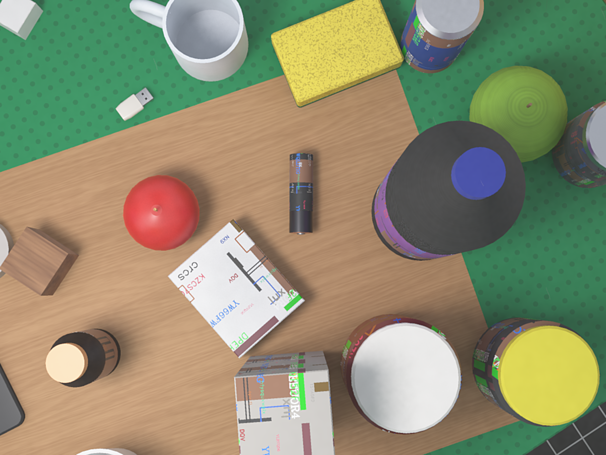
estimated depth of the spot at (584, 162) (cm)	83
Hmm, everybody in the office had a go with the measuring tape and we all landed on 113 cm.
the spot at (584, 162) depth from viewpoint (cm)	113
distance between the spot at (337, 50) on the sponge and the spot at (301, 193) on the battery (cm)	18
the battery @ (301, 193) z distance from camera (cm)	122
